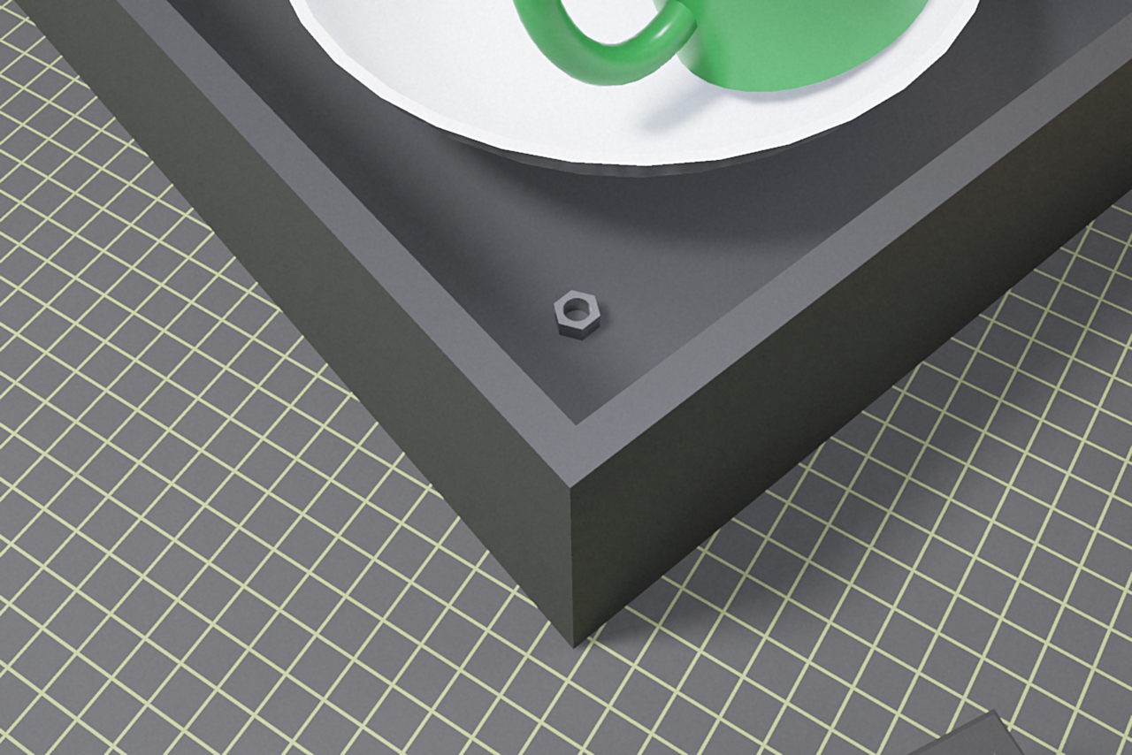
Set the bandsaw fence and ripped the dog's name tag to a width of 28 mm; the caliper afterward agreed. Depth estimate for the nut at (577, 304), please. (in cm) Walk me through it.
Real span ≈ 1.0 cm
Endpoints: (555, 321), (598, 309)
Span in the image = sqrt((598 - 555)^2 + (321 - 309)^2) = 45 px
Focal length ≈ 1160 px
Distance = focal length * real span / span in the image = 1160 * 1.0 / 45 = 25.8 cm
